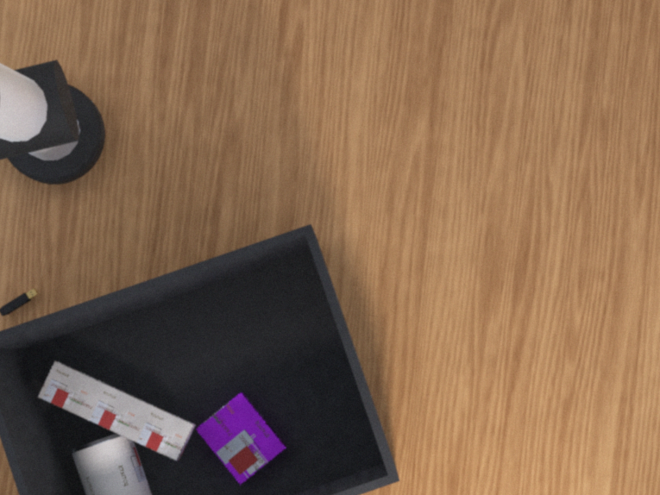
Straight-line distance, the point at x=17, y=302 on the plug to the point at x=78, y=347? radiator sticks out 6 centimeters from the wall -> about 9 centimeters
